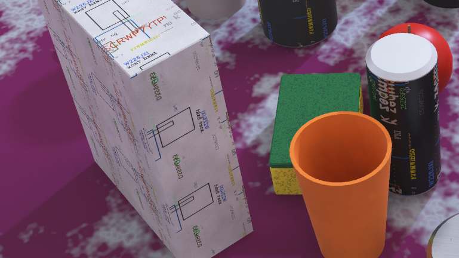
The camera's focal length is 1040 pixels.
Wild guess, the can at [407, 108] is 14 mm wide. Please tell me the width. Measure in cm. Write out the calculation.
Distance from the camera ≈ 78.8 cm
Edge pixels: (372, 117), (438, 111)
Size in the image = √((438 − 372)² + (117 − 111)²) = 66 px
True size = distance from the camera × size in the image / focal length = 78.8 × 66 / 1040 = 5.0 cm
